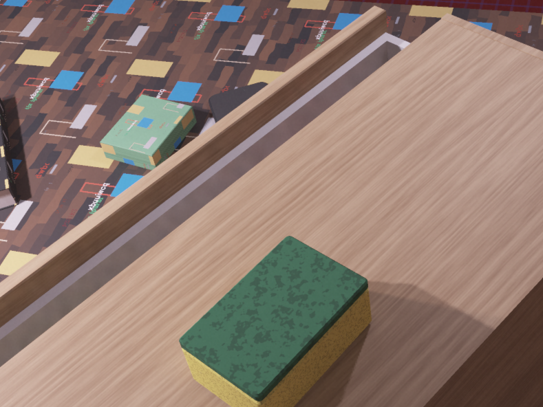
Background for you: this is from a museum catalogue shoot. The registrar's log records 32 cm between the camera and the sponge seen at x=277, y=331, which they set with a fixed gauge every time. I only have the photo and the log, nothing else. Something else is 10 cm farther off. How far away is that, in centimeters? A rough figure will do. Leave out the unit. 42
